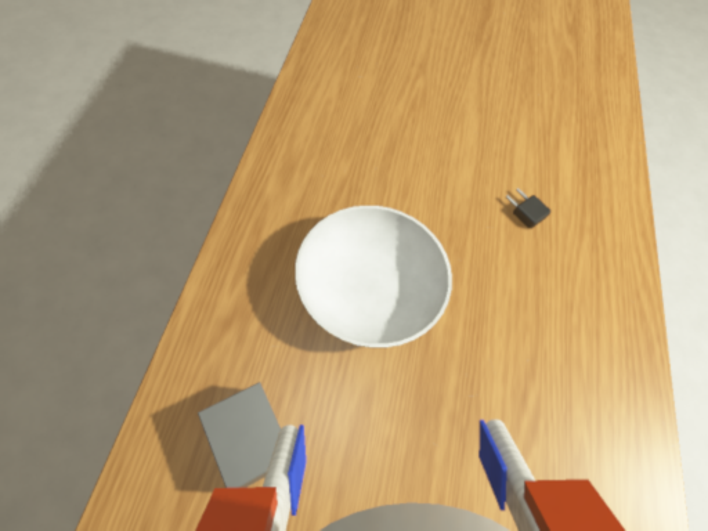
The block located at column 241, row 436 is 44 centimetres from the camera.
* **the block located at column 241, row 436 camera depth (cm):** 44
